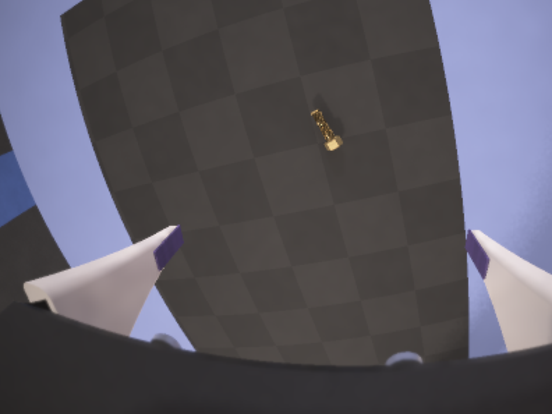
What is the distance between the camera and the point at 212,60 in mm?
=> about 261 mm
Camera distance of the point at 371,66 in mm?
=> about 235 mm
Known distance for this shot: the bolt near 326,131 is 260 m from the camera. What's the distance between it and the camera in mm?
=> That 260 m doesn't fit this picture. I'd estimate 257 mm.
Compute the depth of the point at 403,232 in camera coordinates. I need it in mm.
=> about 291 mm
